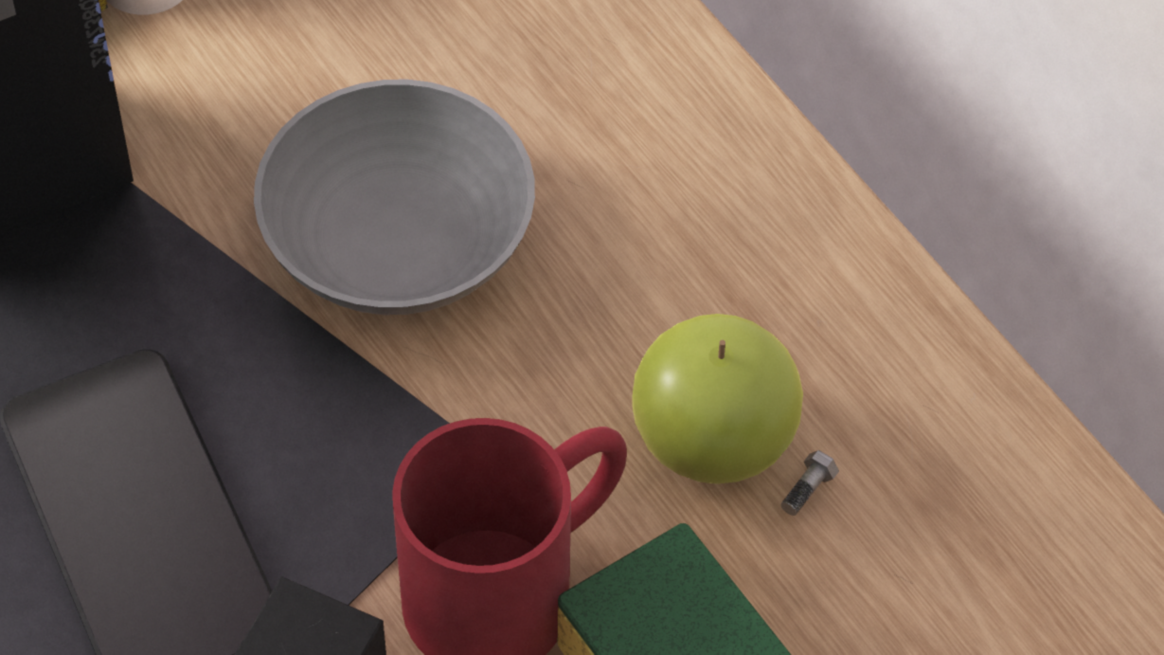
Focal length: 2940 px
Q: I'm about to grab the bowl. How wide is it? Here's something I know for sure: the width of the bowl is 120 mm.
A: 120 mm
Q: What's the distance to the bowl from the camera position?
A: 1295 mm
